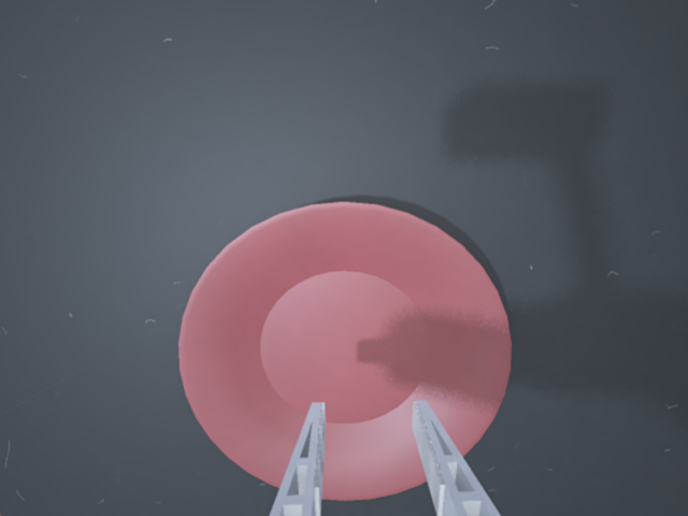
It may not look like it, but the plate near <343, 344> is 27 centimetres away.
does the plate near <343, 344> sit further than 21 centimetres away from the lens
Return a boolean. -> True
